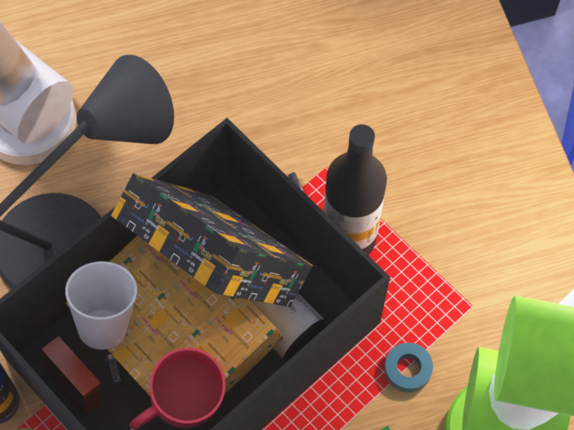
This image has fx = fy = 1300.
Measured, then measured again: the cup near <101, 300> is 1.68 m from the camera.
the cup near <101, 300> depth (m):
1.68
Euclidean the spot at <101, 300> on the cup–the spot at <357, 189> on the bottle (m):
0.36
